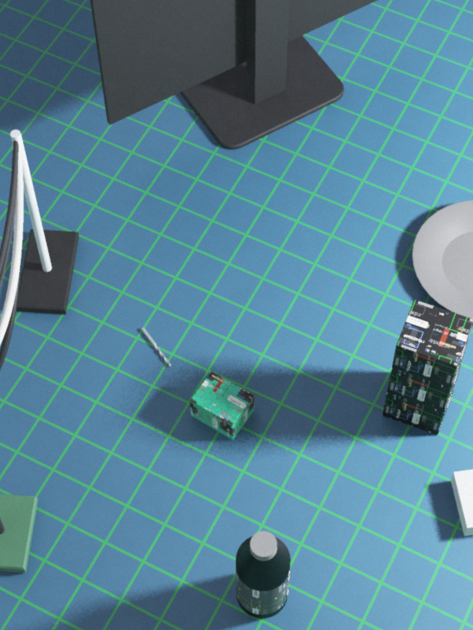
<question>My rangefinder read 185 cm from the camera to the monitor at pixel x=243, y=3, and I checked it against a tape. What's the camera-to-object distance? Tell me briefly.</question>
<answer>185 cm from the camera.</answer>
